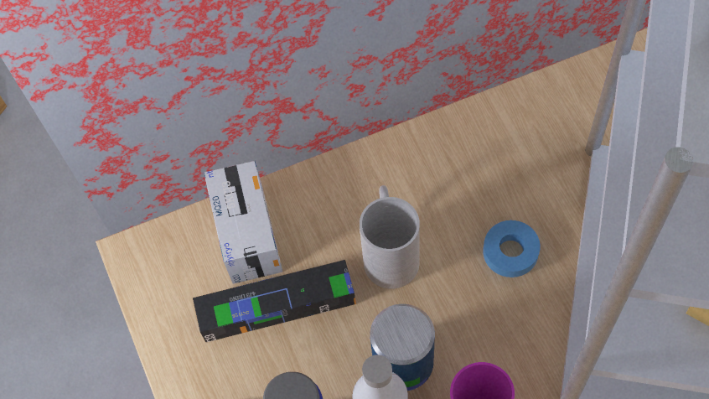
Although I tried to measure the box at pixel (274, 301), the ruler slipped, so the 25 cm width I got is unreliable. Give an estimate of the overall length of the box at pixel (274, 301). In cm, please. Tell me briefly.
It's 19 cm long.
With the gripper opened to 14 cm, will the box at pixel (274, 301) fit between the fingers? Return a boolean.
true
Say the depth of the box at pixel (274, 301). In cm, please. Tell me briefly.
Somewhere near 131 cm.
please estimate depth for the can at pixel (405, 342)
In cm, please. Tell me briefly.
Depth: 122 cm.
